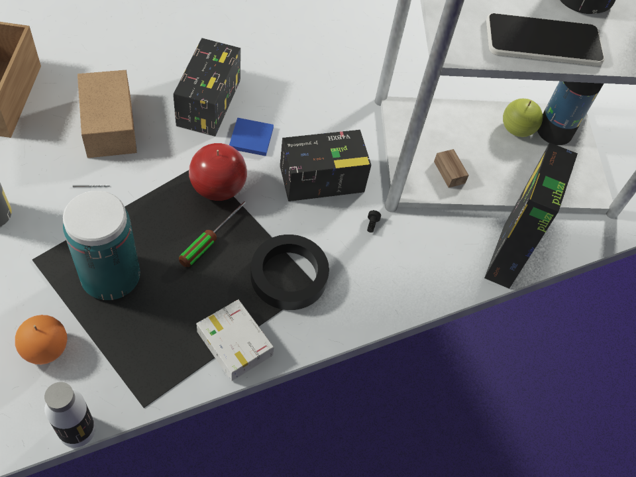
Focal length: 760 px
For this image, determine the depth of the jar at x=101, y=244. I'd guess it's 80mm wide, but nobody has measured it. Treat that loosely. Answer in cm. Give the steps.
Actual size ~ 7.6 cm
Endpoints: (72, 255), (133, 235)
Size in pixels = sqrt((133 - 72)**2 + (255 - 235)**2) = 64 px
Distance from the camera = focal length * actual size / size in pixels = 760 * 7.6 / 64 = 90.2 cm
